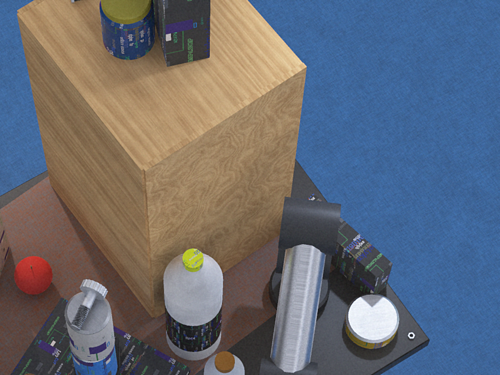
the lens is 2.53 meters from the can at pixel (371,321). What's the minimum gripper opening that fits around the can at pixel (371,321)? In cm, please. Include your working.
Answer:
Distance from the camera = 253.0 cm (given)
Edges: (345, 314), (397, 327)
Span in the image = sqrt((397 - 345)**2 + (327 - 314)**2) = 54 px
Focal length ~ 1540 px
True span = distance from the camera * span in the image / focal length = 253.0 * 54 / 1540 = 8.9 cm
